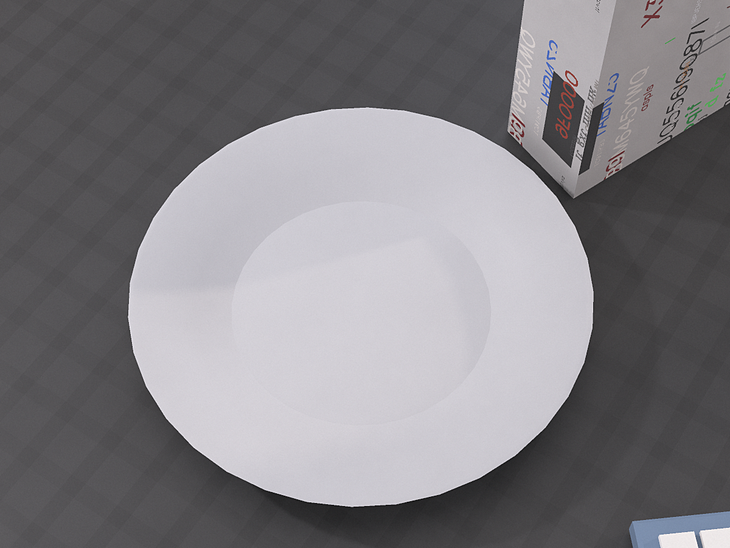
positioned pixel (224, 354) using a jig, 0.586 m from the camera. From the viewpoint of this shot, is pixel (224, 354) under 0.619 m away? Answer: Yes.
